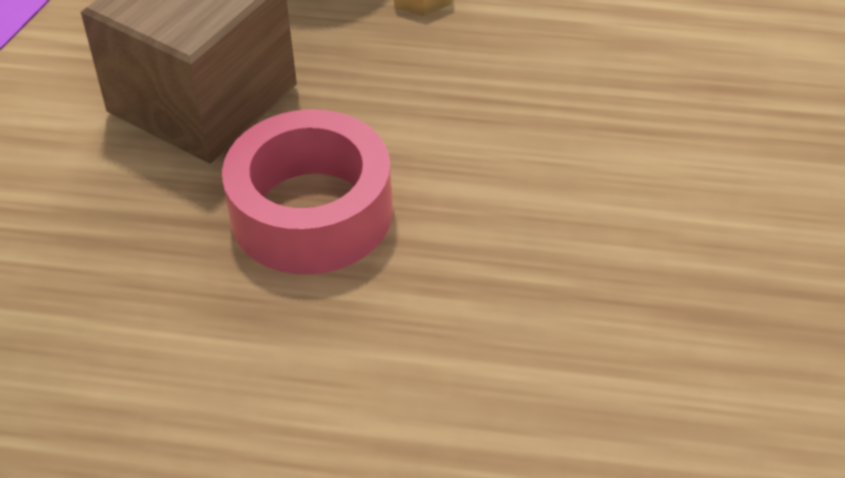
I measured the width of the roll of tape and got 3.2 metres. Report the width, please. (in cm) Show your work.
3.2 metres can't be right, so I'll go by the picture.
Distance from the camera ~ 39.5 cm
Opposite edges: (226, 200), (391, 183)
Size in pixels = sqrt((391 - 226)**2 + (200 - 183)**2) = 166 px
Focal length ~ 1430 px
Physical size = distance from the camera * size in pixels / focal length = 39.5 * 166 / 1430 = 4.6 cm
